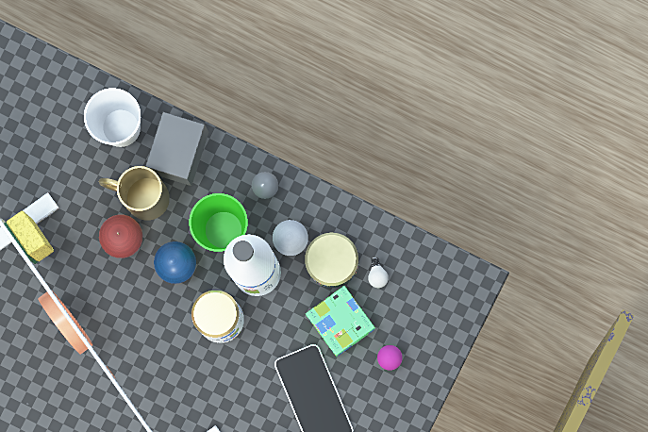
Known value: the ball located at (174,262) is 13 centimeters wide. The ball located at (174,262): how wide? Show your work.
Physical size ≈ 13.0 cm (your figure)
Answer: 13.0 cm
